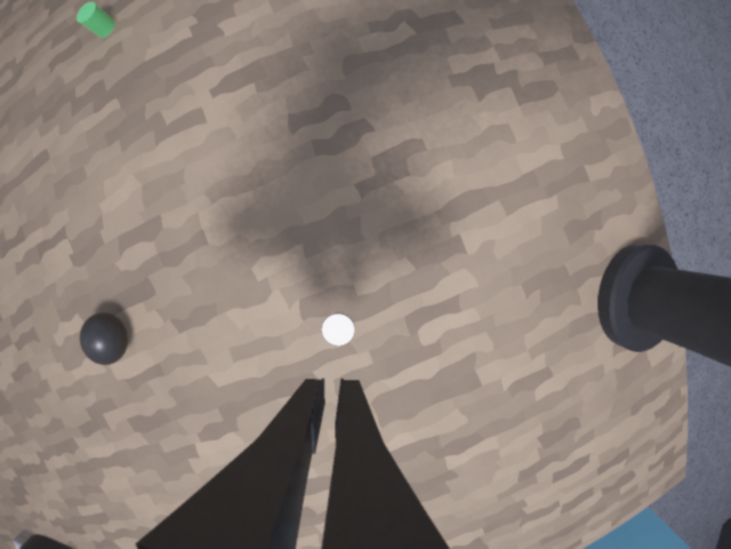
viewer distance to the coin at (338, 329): 25.9 centimetres
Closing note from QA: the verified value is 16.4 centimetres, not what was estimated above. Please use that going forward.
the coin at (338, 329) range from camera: 16.4 centimetres
